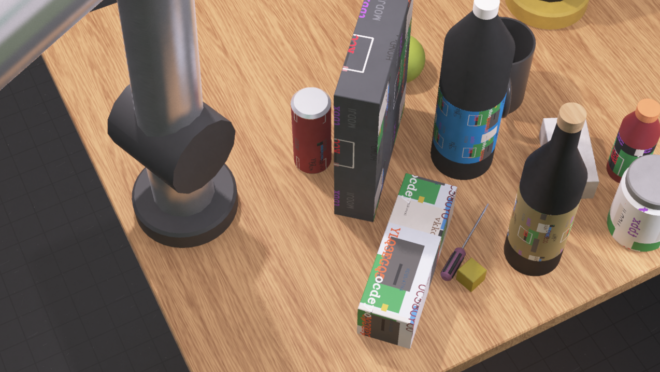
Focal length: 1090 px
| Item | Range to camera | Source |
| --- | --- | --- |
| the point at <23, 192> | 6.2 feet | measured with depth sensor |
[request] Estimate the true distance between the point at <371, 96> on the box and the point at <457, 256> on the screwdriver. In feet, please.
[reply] roughly 0.7 feet
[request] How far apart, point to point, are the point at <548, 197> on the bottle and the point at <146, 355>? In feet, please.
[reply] roughly 3 feet
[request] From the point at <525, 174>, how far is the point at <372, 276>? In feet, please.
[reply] roughly 0.6 feet
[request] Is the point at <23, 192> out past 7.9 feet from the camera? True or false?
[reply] false
